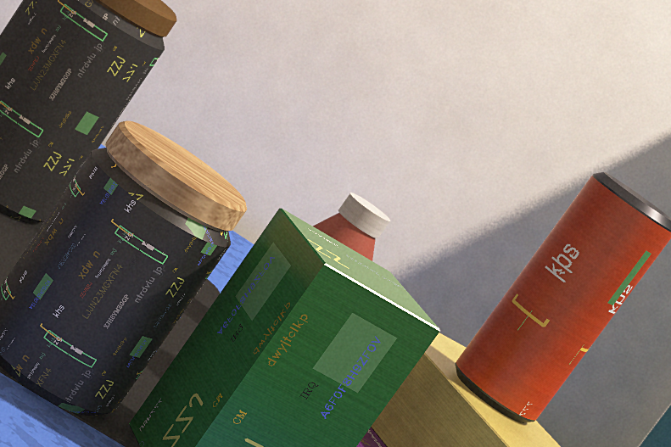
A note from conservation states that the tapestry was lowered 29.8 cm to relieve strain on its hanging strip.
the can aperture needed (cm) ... 5.2
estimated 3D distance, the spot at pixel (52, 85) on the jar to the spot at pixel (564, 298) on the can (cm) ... 31.9
